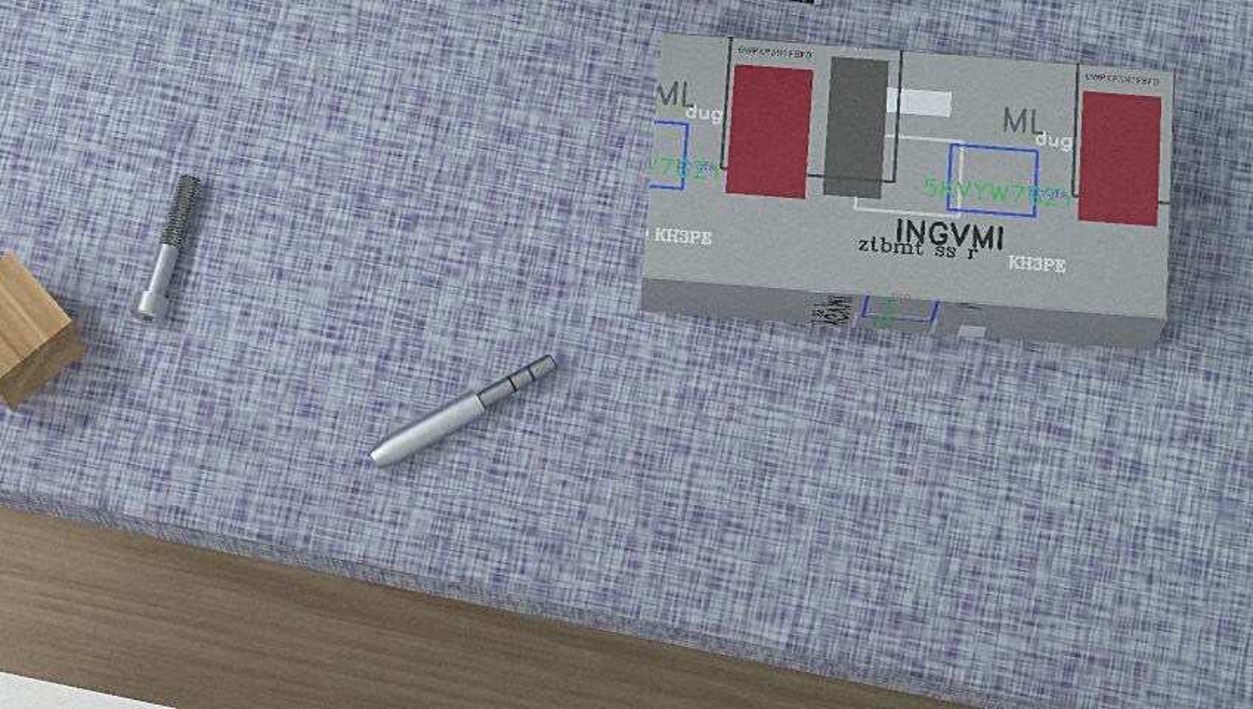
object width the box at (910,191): 9.7 cm
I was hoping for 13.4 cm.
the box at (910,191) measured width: 9.7 cm
